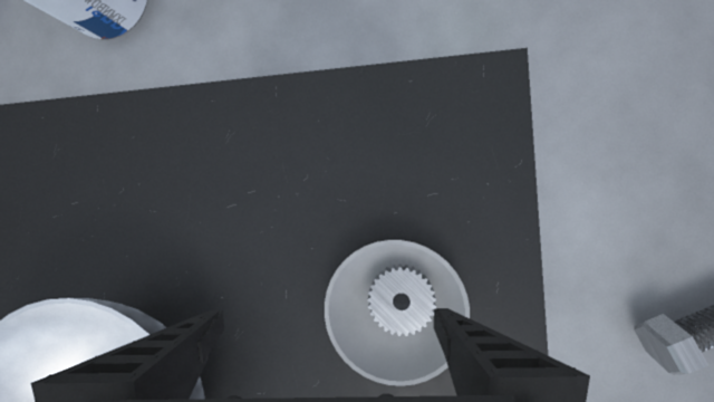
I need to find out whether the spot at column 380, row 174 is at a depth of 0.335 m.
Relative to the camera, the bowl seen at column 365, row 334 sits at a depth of 0.239 m.
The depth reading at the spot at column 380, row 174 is 0.245 m.
